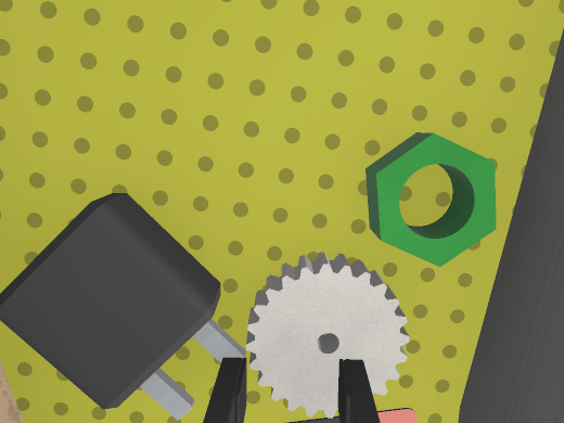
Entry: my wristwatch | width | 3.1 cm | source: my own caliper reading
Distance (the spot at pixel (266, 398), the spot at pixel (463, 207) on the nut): 8.7 cm
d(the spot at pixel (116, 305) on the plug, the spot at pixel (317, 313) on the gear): 5.5 cm
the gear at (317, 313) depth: 14 cm
